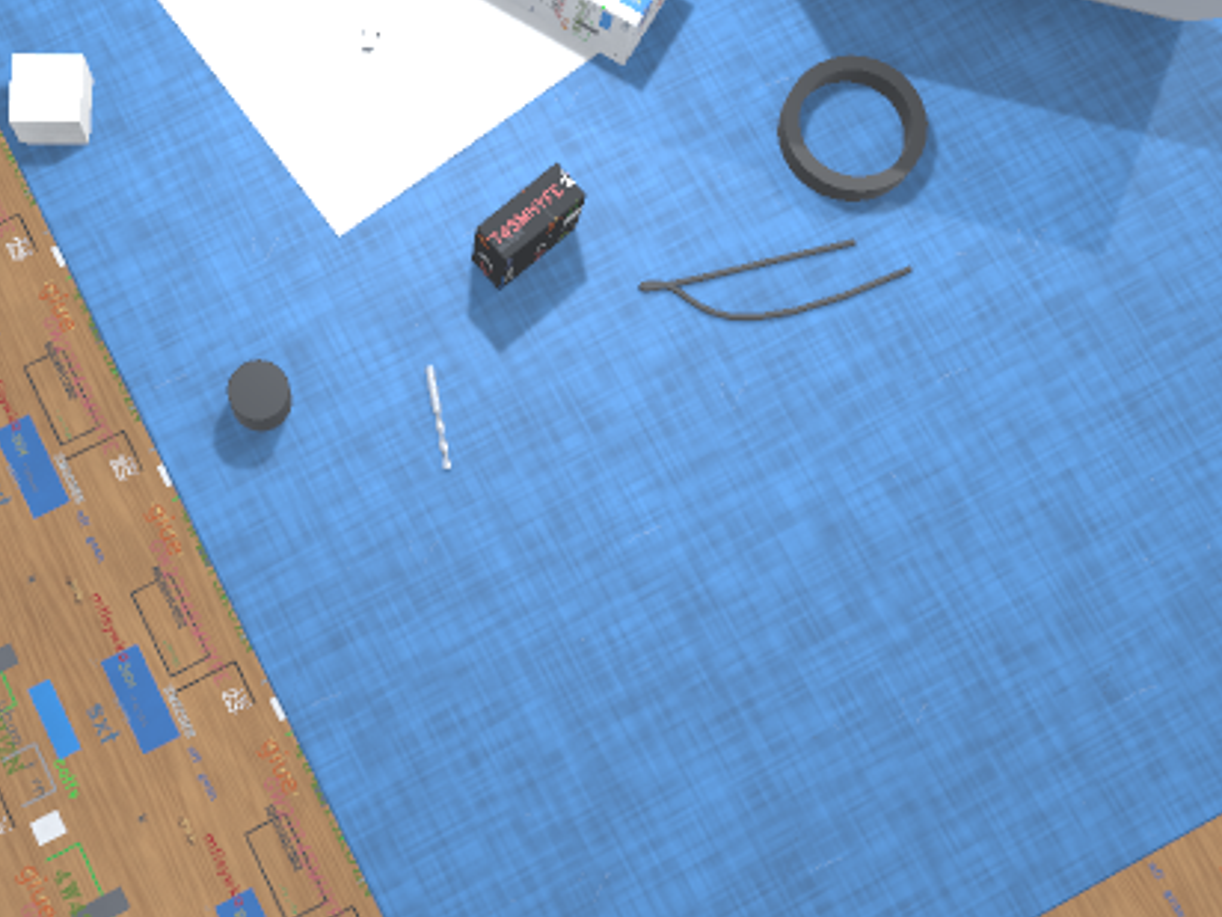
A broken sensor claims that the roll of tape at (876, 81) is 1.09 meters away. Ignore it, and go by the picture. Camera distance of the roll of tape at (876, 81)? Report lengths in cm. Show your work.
Actual size ~ 9.5 cm
Edges: (792, 88), (911, 167)
Size in the image = sqrt((911 - 792)**2 + (167 - 88)**2) = 143 px
Focal length ~ 2060 px
Distance from the camera = focal length * actual size / size in the image = 2060 * 9.5 / 143 = 136.9 cm
